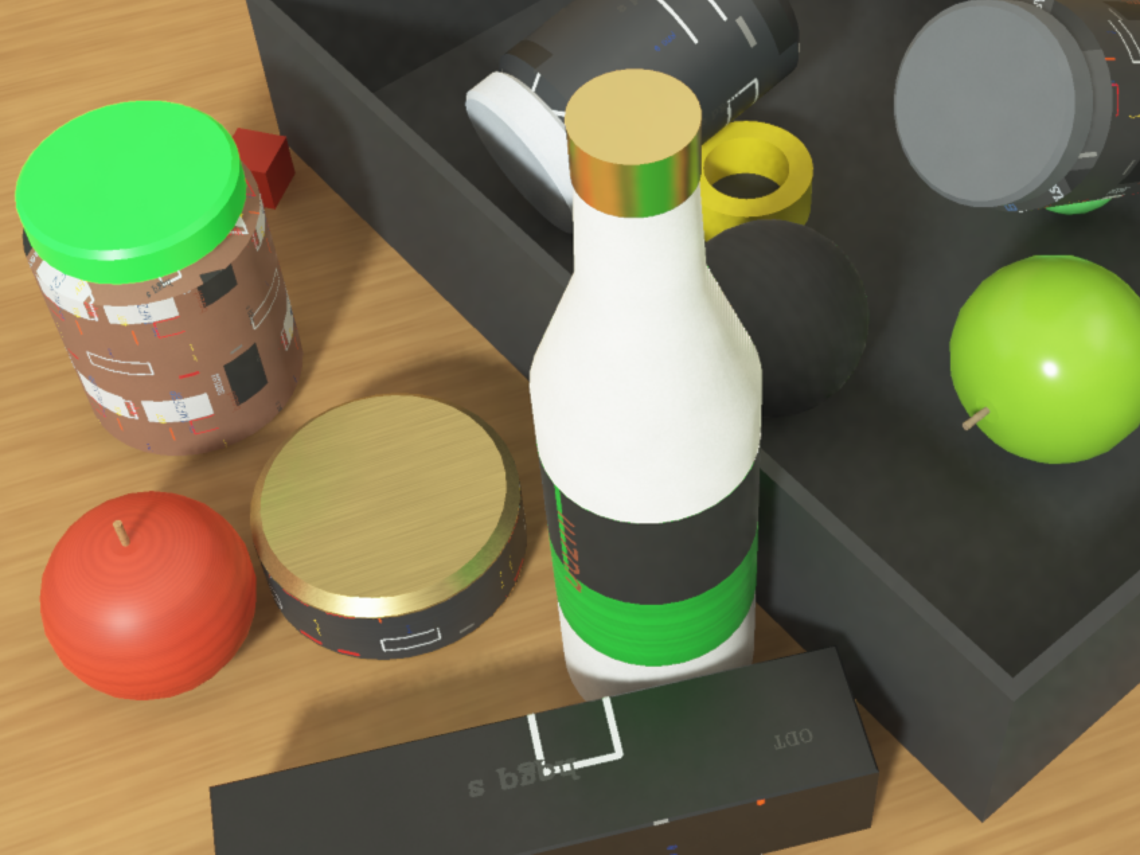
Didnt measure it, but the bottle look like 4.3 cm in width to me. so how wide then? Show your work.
Distance ≈ 46.8 cm
Endpoints: (532, 394), (760, 366)
Span in the image = √((760 - 532)² + (394 - 366)²) = 230 px
Focal length ≈ 1850 px
Actual span = distance × span in the image / focal length = 46.8 × 230 / 1850 = 5.8 cm
